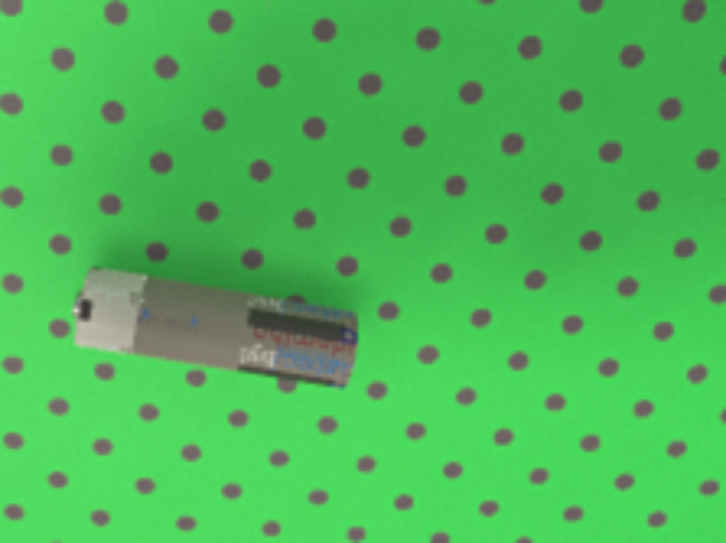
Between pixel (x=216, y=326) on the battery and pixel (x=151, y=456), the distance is 1.7 inches.
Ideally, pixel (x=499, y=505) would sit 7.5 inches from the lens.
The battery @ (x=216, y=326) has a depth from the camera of 6.6 inches.
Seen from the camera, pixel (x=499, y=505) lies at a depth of 8.2 inches.
